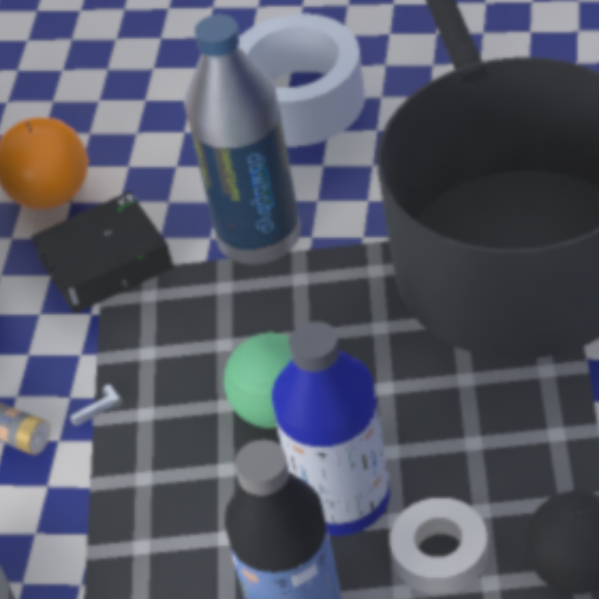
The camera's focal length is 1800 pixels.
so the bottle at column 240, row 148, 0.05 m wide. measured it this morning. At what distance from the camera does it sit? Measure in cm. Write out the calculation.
Physical size = 5.0 cm (given)
Edges: (195, 147), (281, 130)
Apparent size = sqrt((281 - 195)**2 + (147 - 130)**2) = 88 px
Distance from the camera = focal length * physical size / apparent size = 1800 * 5.0 / 88 = 102.3 cm
